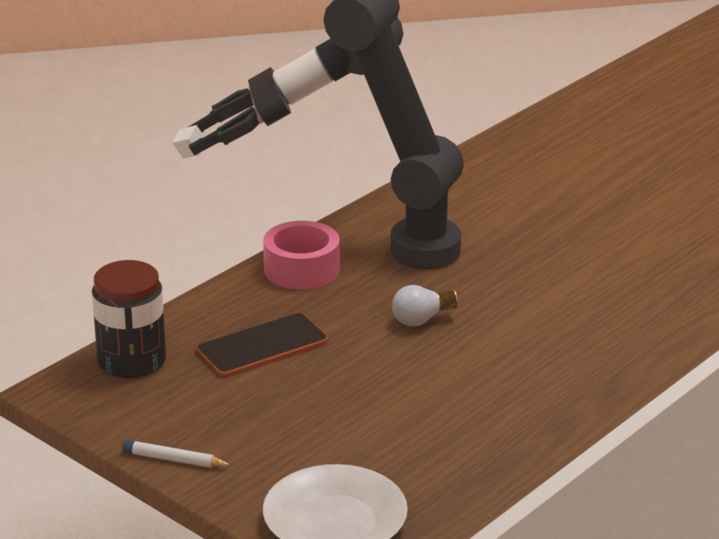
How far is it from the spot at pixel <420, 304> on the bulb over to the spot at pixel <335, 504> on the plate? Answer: approx. 39 centimeters
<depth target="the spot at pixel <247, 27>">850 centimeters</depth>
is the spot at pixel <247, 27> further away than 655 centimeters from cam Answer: yes
